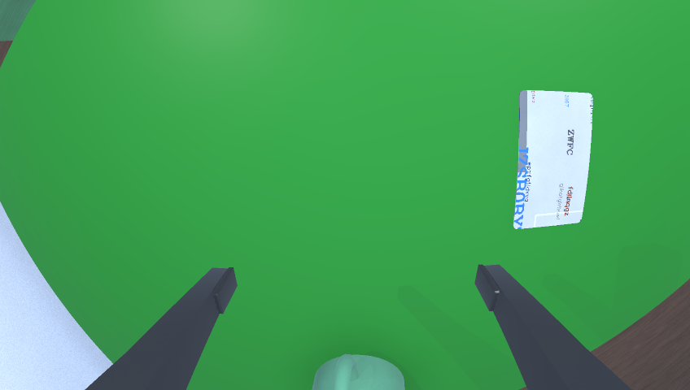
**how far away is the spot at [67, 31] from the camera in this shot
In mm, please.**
167

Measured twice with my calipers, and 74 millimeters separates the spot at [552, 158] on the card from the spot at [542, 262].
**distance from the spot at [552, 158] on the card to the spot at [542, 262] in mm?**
74

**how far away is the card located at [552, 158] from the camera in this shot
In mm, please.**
171

